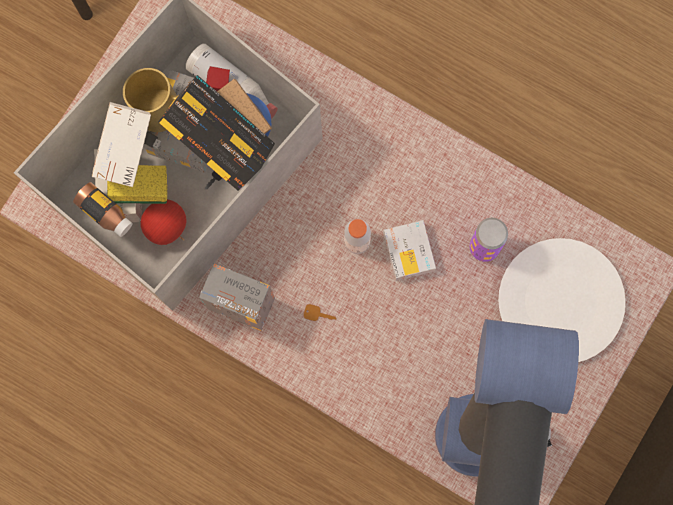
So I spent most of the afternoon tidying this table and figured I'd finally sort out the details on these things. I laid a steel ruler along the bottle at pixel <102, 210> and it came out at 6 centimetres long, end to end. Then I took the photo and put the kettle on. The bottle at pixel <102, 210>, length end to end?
6 centimetres
